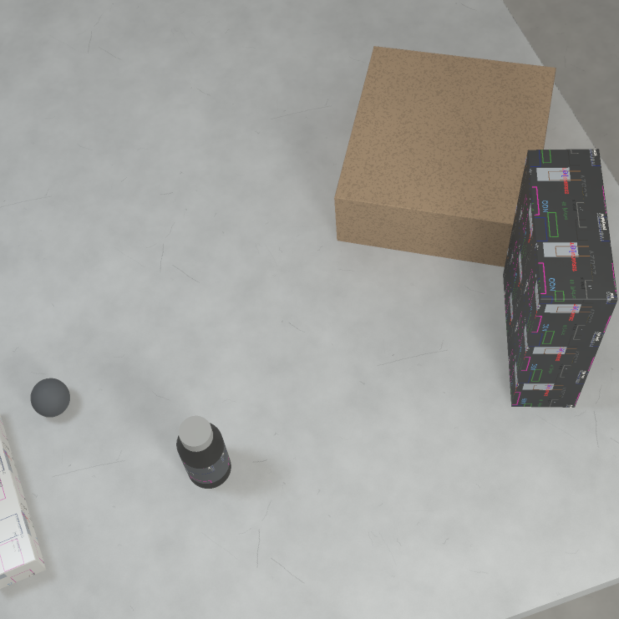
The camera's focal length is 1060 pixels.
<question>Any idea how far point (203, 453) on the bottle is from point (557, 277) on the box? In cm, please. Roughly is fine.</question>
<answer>35</answer>
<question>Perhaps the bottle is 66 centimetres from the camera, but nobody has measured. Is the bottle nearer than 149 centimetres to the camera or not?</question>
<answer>Yes.</answer>
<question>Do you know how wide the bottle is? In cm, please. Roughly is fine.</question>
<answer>4</answer>
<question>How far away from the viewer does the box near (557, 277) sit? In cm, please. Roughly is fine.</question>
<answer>86</answer>
